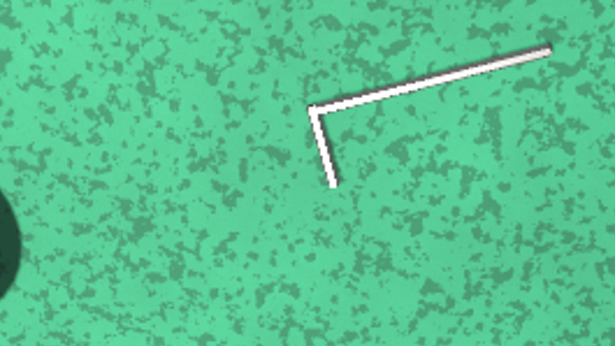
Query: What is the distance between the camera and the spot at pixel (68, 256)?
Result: Roughly 31.7 centimetres from the viewpoint.
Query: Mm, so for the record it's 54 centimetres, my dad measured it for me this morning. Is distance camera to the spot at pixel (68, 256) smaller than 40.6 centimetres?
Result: No
